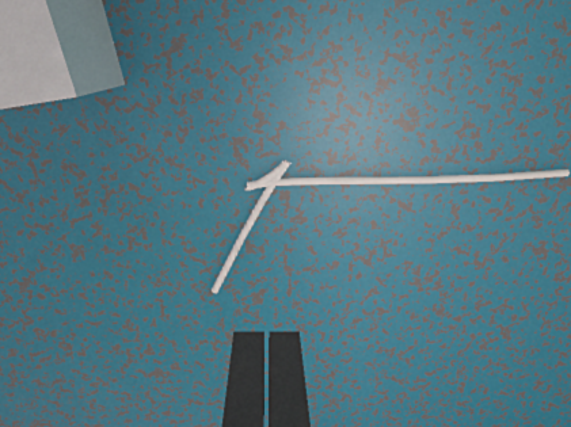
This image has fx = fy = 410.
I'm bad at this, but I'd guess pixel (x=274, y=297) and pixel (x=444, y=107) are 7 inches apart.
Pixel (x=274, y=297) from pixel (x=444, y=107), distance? 5 inches
